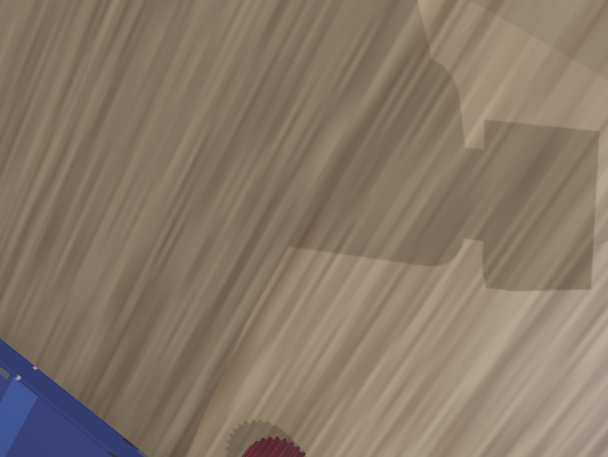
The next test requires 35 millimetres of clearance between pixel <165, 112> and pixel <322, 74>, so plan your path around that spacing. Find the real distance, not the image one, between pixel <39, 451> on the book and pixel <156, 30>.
144 millimetres
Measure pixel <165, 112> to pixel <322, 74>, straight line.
50 millimetres
